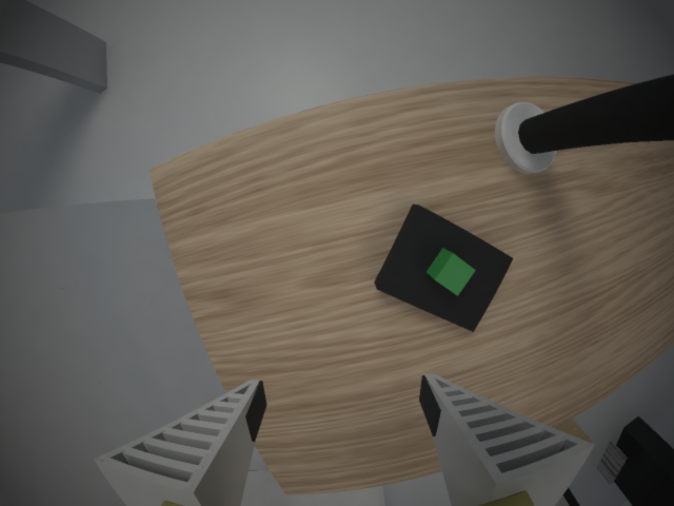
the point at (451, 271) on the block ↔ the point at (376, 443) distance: 30.7 centimetres
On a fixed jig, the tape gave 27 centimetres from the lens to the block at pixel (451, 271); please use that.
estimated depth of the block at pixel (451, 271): 27 centimetres
